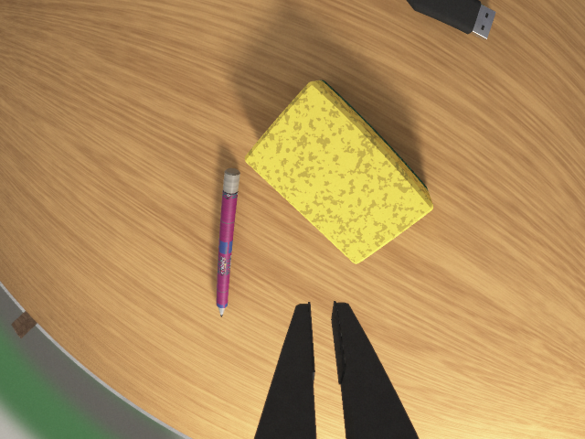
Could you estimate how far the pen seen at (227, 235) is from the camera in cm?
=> 21.2
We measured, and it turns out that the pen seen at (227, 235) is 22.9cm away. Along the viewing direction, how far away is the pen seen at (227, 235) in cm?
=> 22.9
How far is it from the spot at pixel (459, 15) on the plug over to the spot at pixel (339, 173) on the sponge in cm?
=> 11.6
